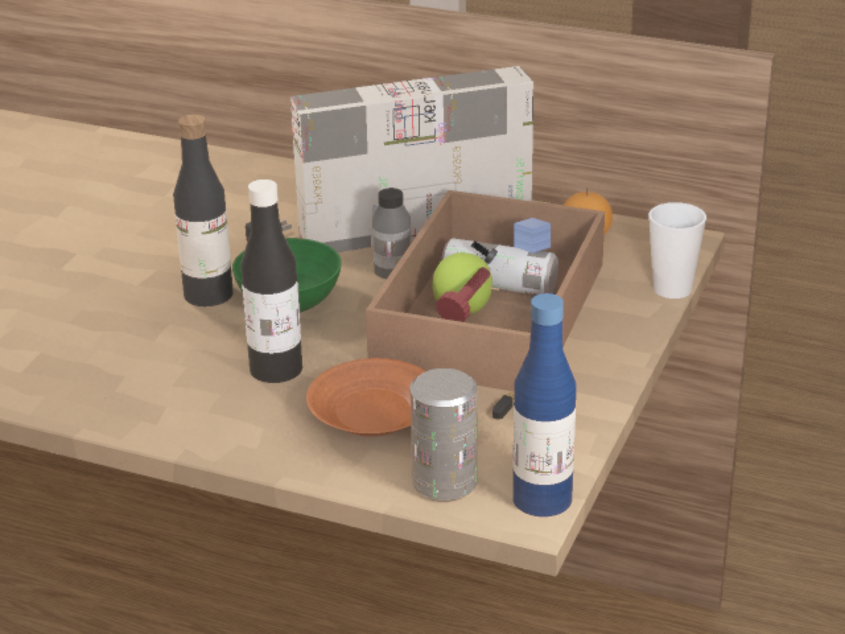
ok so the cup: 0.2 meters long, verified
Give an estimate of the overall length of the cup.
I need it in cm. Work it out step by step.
True size: about 20.0 cm (as stated)
Answer: 20.0 cm
